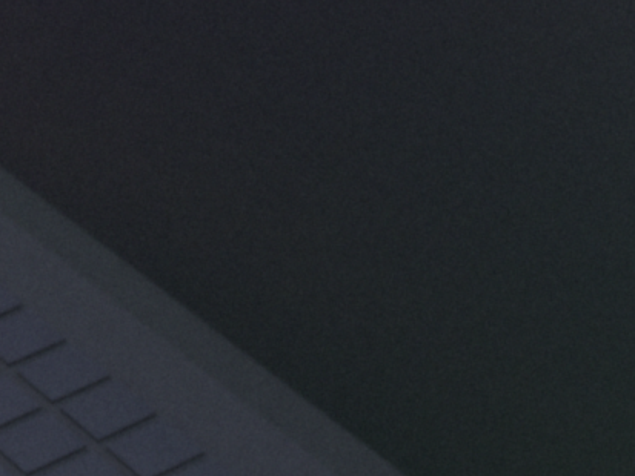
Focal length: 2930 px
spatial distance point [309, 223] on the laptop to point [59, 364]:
2.8 in
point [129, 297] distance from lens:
27.7 in
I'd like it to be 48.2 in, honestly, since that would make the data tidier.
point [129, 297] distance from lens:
27.7 in
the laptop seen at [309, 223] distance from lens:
26.2 in
